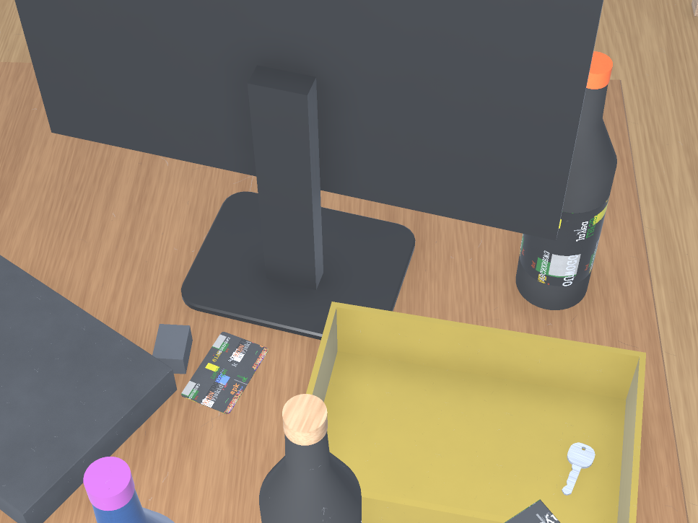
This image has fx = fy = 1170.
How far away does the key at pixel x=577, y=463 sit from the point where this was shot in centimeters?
About 108.8 cm

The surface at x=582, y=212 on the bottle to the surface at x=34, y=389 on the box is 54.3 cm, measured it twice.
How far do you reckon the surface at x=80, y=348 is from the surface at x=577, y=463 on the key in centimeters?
About 48.8 cm

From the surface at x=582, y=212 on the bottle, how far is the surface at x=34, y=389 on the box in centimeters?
54.3 cm

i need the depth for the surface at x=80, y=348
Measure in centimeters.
About 113.9 cm

